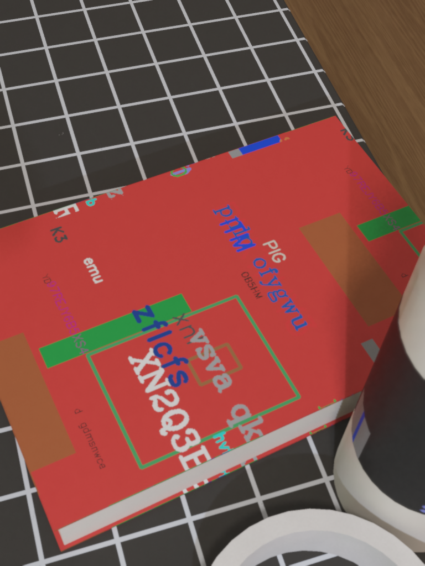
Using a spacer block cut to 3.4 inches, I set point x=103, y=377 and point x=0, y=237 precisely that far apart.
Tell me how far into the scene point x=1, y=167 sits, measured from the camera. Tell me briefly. 16.9 inches.
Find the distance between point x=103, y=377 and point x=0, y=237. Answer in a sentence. It's 3.4 inches, as stated.
